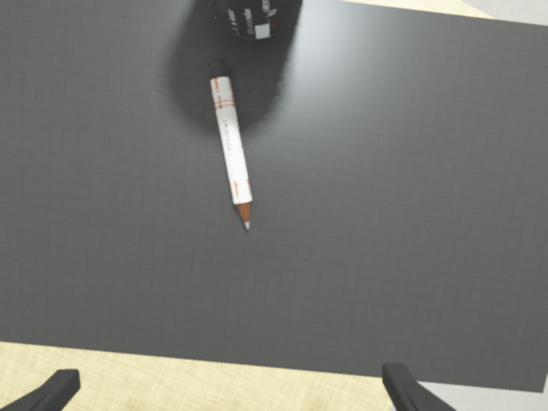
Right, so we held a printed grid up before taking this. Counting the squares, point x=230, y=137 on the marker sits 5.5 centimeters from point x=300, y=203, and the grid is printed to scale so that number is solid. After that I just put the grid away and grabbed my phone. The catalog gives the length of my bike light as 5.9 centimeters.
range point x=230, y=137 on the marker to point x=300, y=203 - 5.5 centimeters
